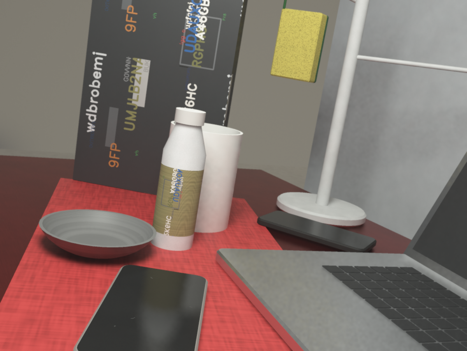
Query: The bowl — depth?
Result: 57.1 centimeters
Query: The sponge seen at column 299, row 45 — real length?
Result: 9.8 centimeters
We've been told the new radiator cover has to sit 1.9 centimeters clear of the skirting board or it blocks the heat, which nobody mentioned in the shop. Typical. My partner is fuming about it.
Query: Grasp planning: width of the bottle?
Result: 4.3 centimeters
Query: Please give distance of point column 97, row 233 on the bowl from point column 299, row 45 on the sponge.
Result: 42.5 centimeters
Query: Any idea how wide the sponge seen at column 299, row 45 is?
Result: 6.9 centimeters
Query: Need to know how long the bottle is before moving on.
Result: 14.3 centimeters
